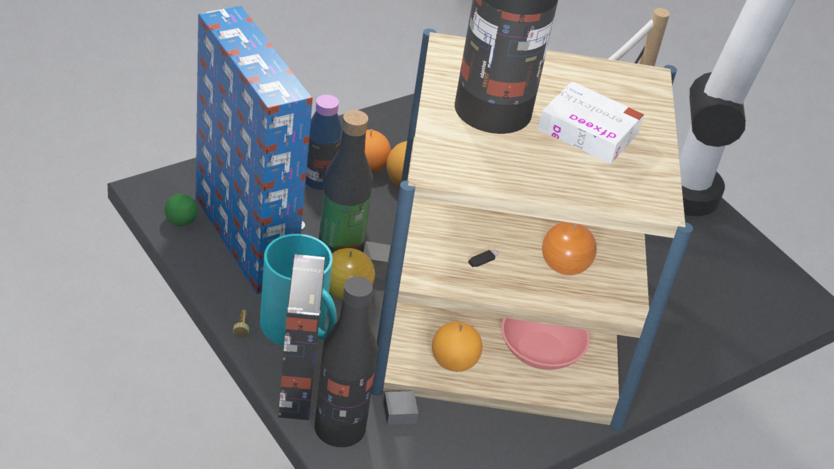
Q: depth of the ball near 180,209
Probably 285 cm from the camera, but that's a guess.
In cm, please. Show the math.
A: True size ≈ 4.1 cm
Opposite edges: (164, 210), (196, 210)
Size in pixels = 196 - 164 = 32 px
Focal length ≈ 1340 px
Distance from the camera = focal length × true size / size in pixels = 1340 × 4.1 / 32 = 171.7 cm
